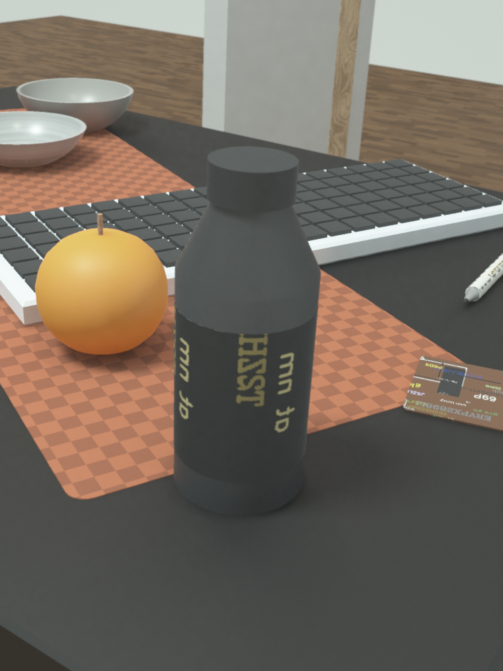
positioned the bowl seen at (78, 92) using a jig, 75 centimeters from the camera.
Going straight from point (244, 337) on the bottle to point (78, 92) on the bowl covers 55.7 centimeters.
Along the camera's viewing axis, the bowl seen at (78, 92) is 75 centimeters out.
